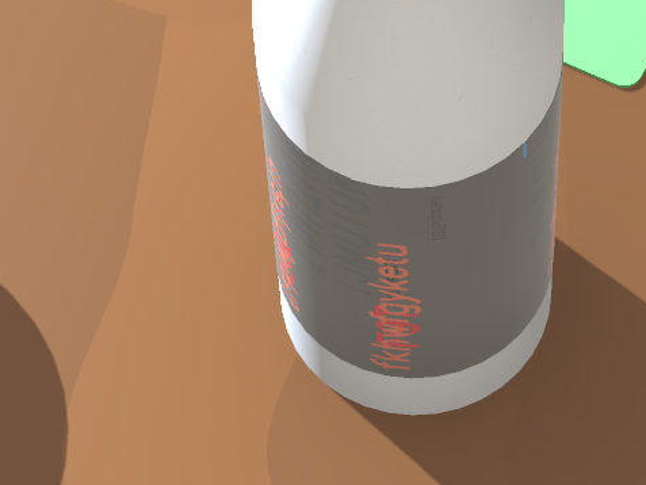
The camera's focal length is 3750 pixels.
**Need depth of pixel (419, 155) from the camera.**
52.6 centimeters.

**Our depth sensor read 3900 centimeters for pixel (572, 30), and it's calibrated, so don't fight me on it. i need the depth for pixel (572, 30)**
It looks closer to 63.8 centimeters, so I'd double-check that 3900 centimeters.

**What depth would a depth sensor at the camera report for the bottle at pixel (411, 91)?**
51.6 centimeters.

